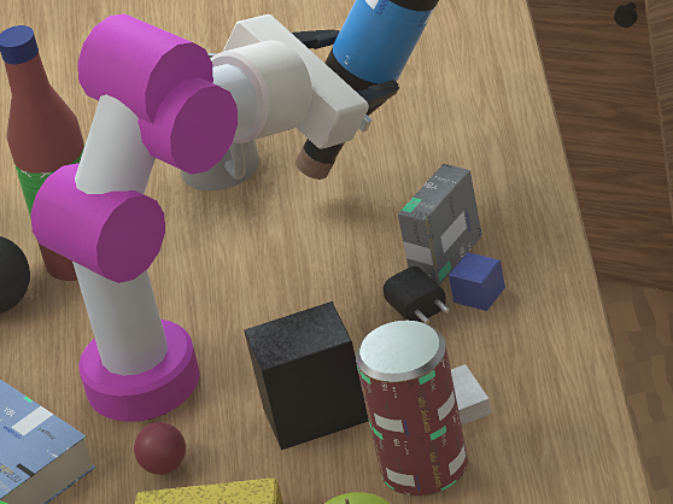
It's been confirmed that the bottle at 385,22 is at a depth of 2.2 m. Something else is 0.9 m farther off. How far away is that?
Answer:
3.1 m.
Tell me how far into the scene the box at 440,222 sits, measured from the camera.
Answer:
2.2 m.
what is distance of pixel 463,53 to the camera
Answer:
2.5 m.
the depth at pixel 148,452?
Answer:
2.1 m.
